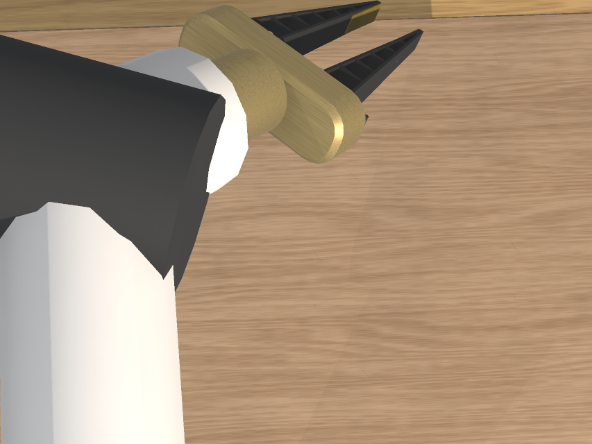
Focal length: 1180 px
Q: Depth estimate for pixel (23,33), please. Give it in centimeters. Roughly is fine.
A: It's about 103 centimeters away.
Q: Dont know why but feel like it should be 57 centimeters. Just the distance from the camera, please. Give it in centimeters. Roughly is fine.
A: 103 centimeters, roughly.
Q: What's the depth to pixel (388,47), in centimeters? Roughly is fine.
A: 65 centimeters, roughly.
